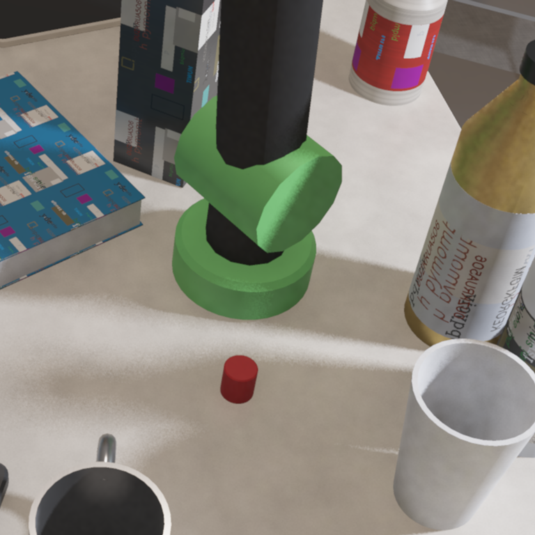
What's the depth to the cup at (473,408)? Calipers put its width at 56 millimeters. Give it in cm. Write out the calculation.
Physical span = 5.6 cm (given)
Edges: (408, 396), (507, 469)
Span in the image = √((507 − 408)² + (469 − 396)²) = 123 px
Focal length ≈ 1170 px
Depth = focal length × physical span / span in the image = 1170 × 5.6 / 123 = 53.3 cm
